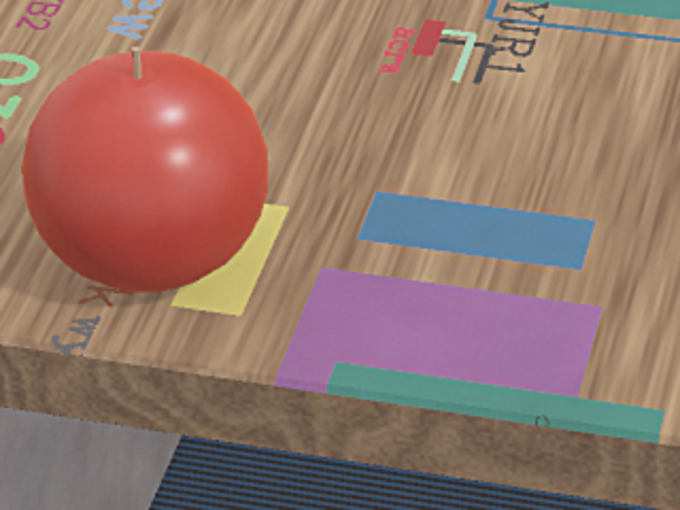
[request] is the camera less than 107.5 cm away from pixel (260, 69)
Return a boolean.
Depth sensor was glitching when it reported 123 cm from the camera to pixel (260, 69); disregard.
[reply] true
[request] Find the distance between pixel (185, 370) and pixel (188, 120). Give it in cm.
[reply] roughly 7.7 cm
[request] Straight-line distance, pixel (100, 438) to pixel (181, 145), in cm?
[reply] roughly 107.5 cm
